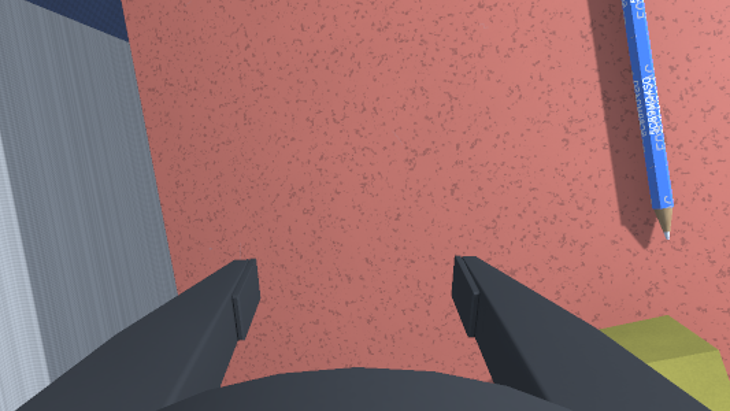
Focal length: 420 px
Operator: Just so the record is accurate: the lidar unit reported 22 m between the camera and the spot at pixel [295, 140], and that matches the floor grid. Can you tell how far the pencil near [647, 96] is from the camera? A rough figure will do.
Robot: 17 centimeters
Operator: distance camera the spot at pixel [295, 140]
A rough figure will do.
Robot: 22 m can't be right. It looks like about 22 centimeters.
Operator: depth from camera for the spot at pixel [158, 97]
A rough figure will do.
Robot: 24 centimeters
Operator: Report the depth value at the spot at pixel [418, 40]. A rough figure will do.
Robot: 20 centimeters
